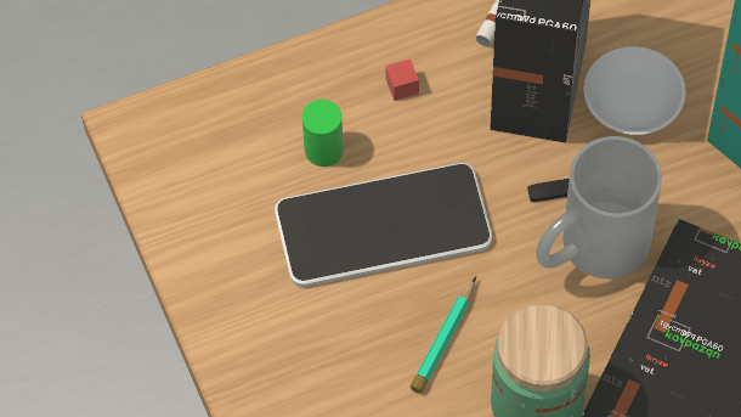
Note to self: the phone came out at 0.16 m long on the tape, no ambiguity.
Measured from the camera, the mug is 1.98 m away.
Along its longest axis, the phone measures 0.16 m.
